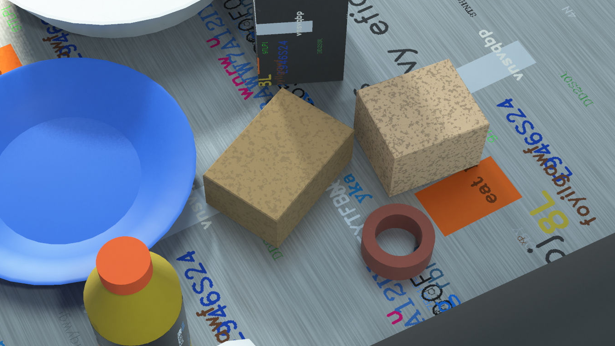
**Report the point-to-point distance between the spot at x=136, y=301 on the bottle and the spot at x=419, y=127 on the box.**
Estimated: 24.2 centimetres.

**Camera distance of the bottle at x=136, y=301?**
Somewhere near 62.1 centimetres.

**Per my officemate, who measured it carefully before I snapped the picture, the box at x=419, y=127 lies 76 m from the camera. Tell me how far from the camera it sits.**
About 75.6 centimetres, going by the photo. Is 76 m a typo?

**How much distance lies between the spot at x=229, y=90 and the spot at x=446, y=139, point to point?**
roughly 17.8 centimetres

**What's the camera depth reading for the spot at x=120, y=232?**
Approximately 75.9 centimetres.

